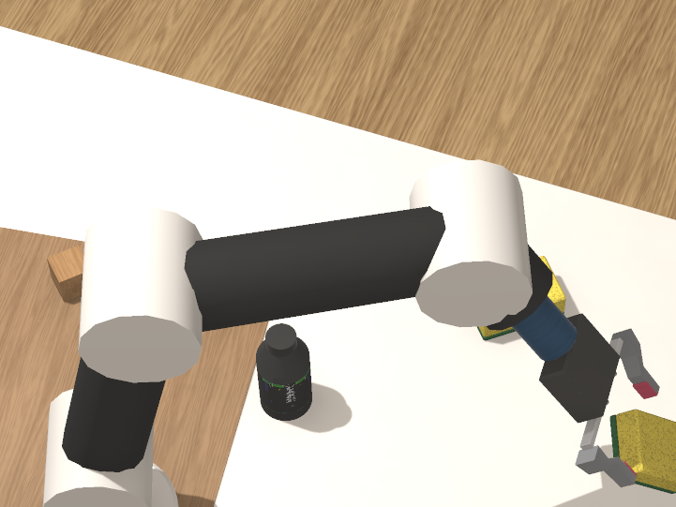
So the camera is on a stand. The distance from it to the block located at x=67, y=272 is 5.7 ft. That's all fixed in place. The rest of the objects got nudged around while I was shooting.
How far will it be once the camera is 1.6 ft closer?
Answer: 4.1 ft
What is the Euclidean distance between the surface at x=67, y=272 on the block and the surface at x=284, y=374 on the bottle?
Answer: 0.8 ft
